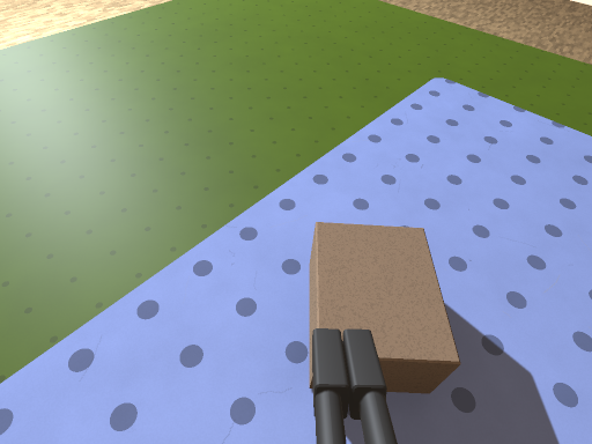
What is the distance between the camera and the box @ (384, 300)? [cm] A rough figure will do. It's roughly 16 centimetres from the lens.
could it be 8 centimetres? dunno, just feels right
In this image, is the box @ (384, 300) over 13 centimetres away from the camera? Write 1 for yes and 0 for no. 1
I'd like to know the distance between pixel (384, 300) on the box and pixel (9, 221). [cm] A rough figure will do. It comes to 23 centimetres.
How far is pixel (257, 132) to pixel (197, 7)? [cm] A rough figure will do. roughly 29 centimetres
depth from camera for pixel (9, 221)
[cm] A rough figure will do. 23 centimetres or so.
